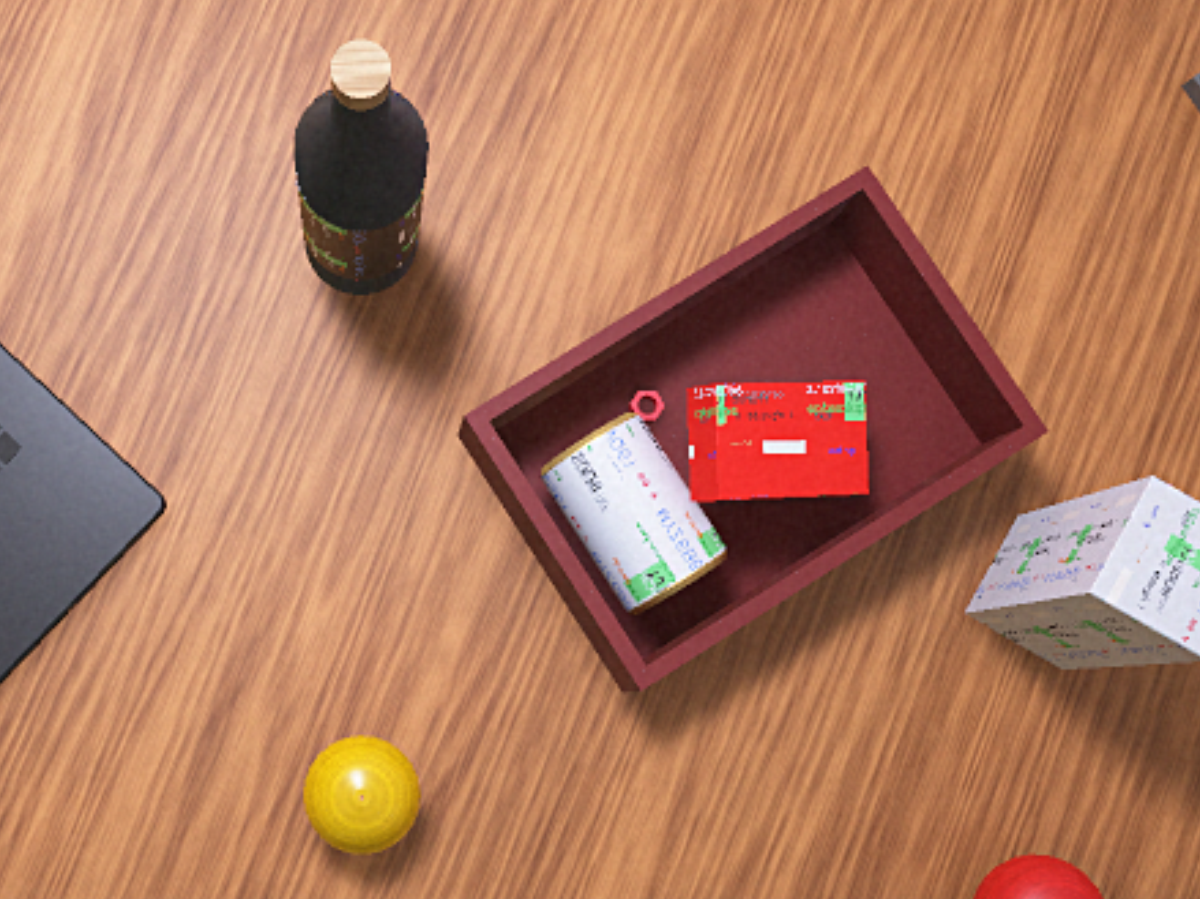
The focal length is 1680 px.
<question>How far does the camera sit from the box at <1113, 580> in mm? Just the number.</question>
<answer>907</answer>
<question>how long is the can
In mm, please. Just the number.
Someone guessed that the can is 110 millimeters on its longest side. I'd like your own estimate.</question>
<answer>109</answer>
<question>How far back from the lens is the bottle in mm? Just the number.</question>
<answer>906</answer>
